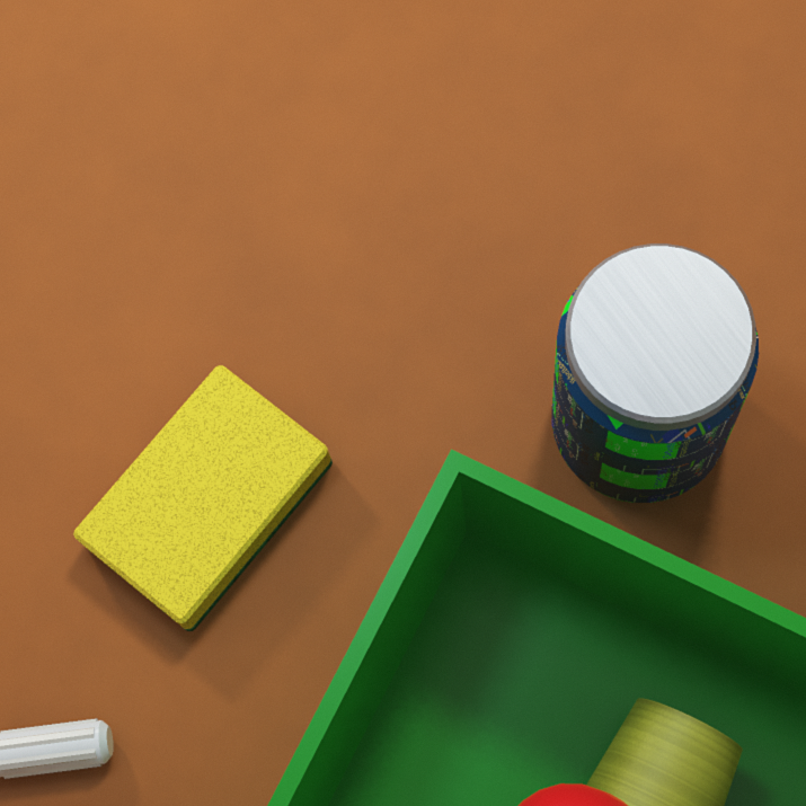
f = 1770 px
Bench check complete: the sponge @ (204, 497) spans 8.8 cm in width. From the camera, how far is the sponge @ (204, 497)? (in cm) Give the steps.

True size = 8.8 cm (as stated)
Edge pixels: (146, 447), (264, 545)
Apparent size = sqrt((264 - 146)^2 + (545 - 447)^2) = 153 px
Distance from the camera = focal length * true size / apparent size = 1770 * 8.8 / 153 = 101.8 cm
